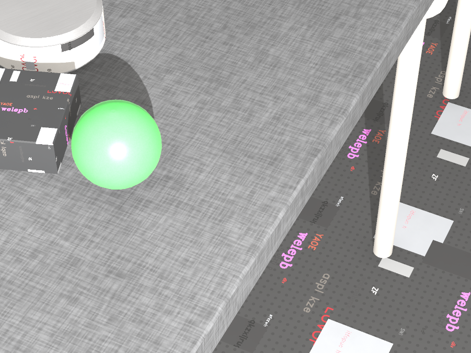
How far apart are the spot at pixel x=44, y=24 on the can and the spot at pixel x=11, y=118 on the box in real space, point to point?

9 cm

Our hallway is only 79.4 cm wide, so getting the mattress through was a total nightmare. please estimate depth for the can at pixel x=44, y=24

79.8 cm

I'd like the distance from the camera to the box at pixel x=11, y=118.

73.9 cm

